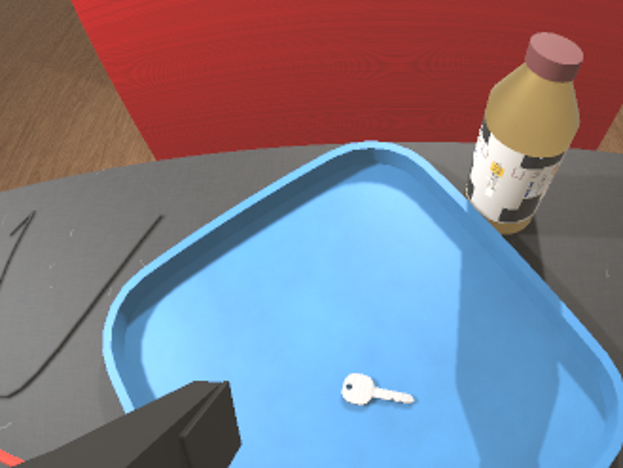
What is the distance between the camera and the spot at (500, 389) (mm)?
246 mm.
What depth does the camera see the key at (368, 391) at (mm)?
257 mm.
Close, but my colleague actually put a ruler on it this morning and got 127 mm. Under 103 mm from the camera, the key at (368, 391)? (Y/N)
N.
